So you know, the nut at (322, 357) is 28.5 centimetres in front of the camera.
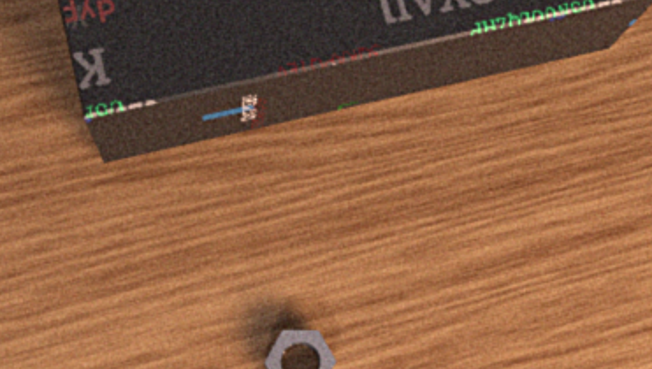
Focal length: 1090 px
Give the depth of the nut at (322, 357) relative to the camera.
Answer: 28.5 centimetres
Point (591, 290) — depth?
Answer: approx. 30.4 centimetres
